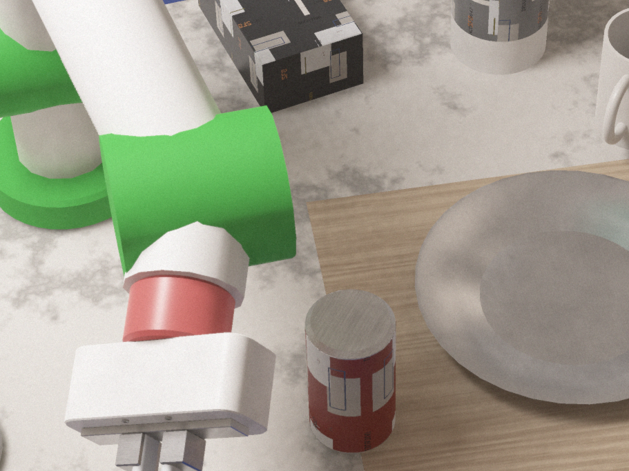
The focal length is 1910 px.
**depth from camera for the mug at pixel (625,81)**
The mug at pixel (625,81) has a depth from the camera of 5.2 feet.

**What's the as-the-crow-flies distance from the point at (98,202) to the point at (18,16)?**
The straight-line distance between the point at (98,202) and the point at (18,16) is 0.6 feet.

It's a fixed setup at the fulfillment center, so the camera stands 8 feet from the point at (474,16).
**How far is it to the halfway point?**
That comes to 4 feet.

